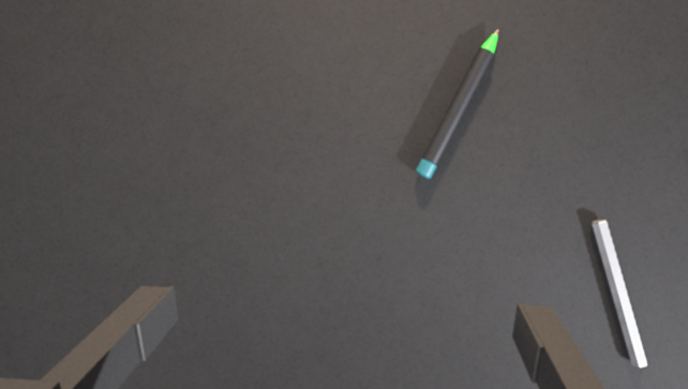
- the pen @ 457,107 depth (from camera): 0.211 m
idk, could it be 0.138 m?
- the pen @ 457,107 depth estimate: 0.211 m
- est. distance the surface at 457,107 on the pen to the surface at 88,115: 0.223 m
